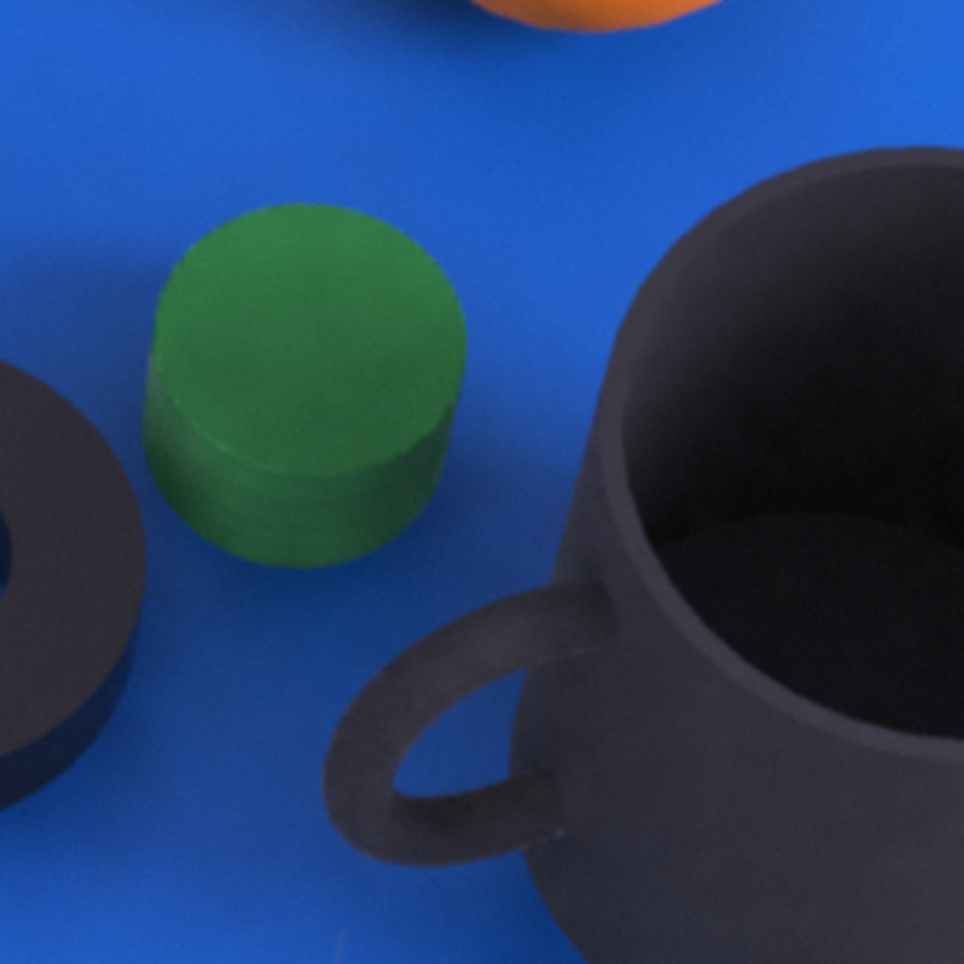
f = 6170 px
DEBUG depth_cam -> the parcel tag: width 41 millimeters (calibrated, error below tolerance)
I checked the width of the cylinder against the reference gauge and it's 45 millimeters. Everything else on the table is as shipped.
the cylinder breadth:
45 millimeters.
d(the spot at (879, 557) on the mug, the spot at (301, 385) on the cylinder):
92 millimeters.
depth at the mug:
917 millimeters.
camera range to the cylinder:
900 millimeters.
